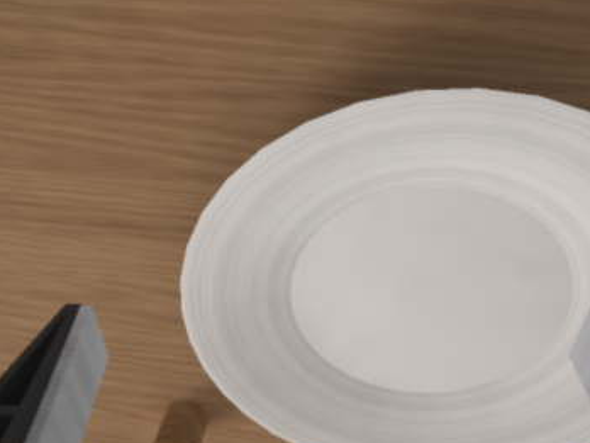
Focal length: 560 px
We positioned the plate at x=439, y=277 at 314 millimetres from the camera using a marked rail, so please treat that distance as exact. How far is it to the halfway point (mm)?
157mm
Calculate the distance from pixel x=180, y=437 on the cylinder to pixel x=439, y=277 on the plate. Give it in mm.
roughly 215mm
